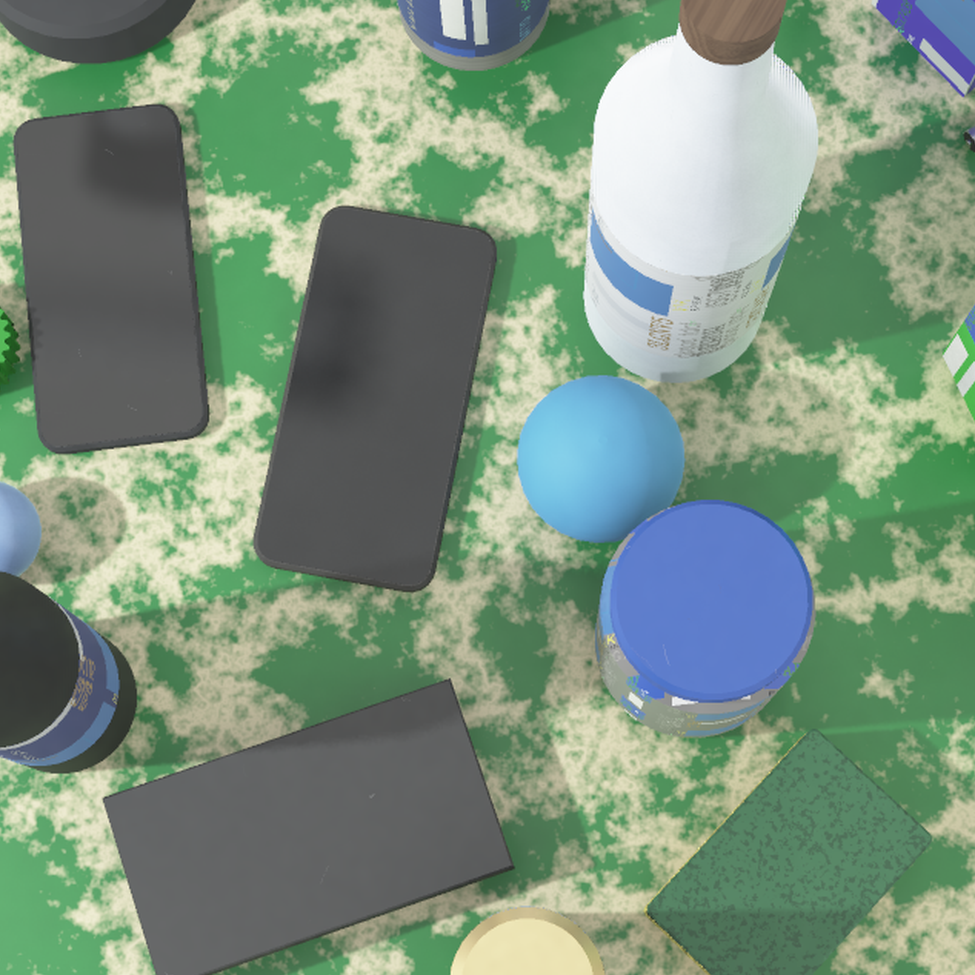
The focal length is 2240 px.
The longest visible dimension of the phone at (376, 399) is 15.6 centimeters.
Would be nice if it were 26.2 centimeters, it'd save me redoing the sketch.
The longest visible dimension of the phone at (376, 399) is 15.6 centimeters.
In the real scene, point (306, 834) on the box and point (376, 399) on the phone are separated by 18.1 centimeters, point to point.
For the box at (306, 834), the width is 7.7 centimeters.
